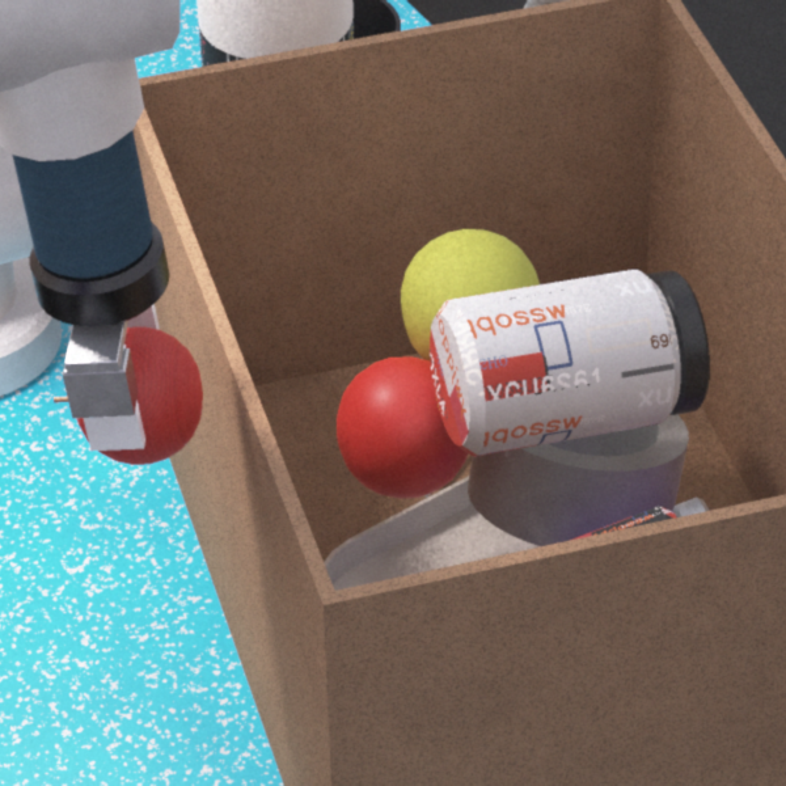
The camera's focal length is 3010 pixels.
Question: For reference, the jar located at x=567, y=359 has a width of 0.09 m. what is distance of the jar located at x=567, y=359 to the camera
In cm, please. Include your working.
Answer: Actual span = 9.0 cm (from the question)
Opposite edges: (557, 282), (583, 437)
Apparent span = sqrt((583 - 557)**2 + (437 - 282)**2) = 157 px
Depth = focal length * actual span / apparent span = 3010 * 9.0 / 157 = 172.5 cm
